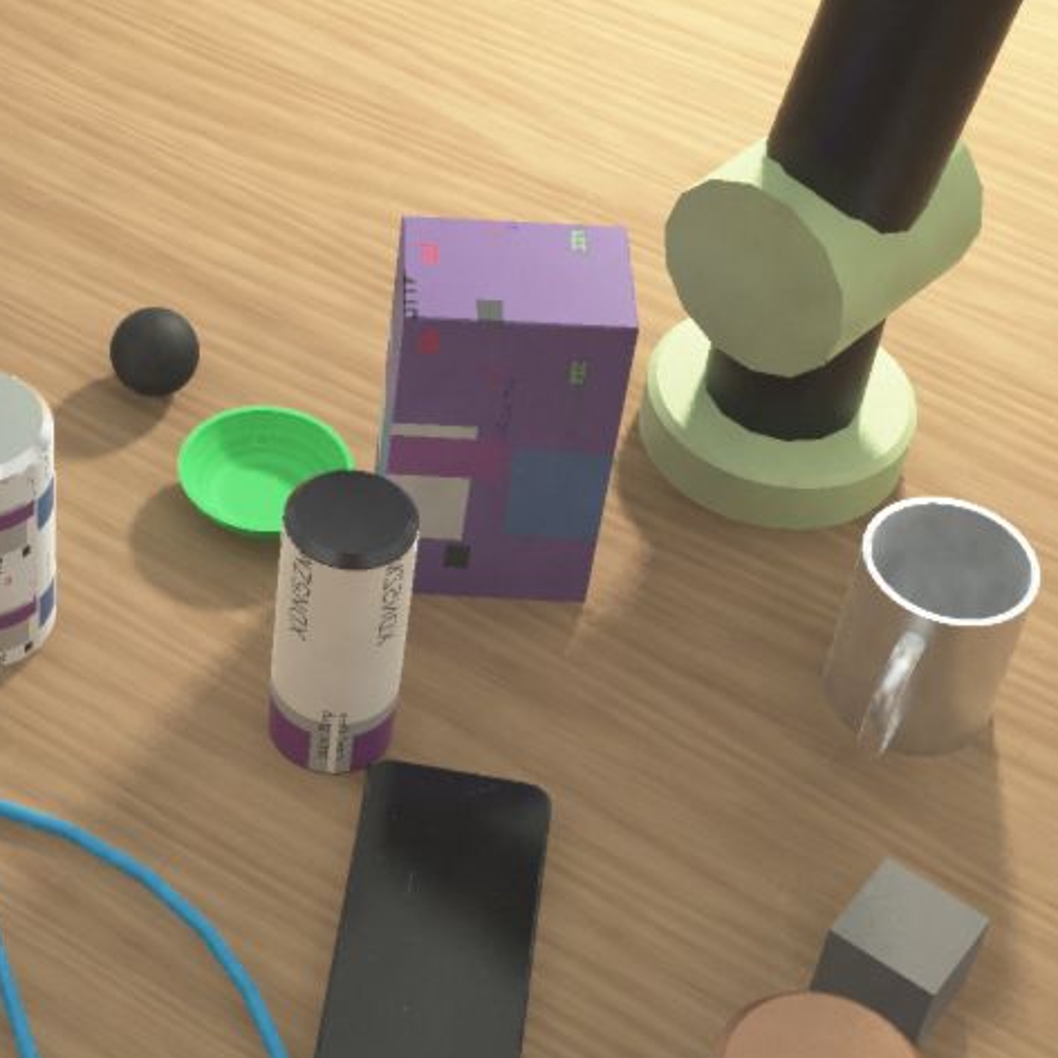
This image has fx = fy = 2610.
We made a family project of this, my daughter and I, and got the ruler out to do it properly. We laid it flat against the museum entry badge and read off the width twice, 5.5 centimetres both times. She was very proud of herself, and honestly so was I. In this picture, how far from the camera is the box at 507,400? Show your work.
True size ≈ 9.8 cm
Edges: (384, 395), (618, 420)
Size in the image = sqrt((618 - 384)^2 + (420 - 395)^2) = 235 px
Depth = focal length * true size / size in the image = 2610 * 9.8 / 235 = 108.8 cm
